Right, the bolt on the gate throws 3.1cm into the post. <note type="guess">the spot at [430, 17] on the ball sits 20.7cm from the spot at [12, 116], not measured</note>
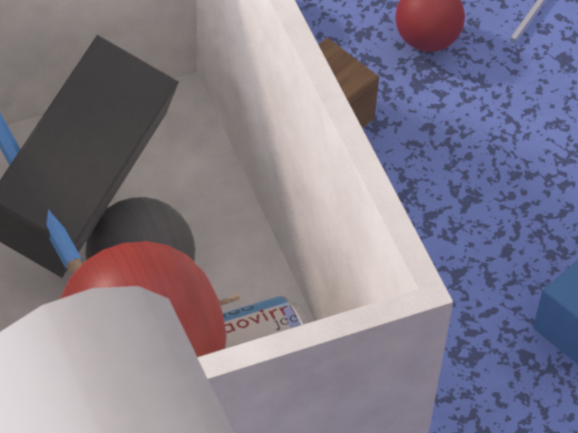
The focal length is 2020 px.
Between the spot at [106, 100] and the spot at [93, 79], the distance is 1.3cm.
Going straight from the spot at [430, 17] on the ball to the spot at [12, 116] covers 24.1cm.
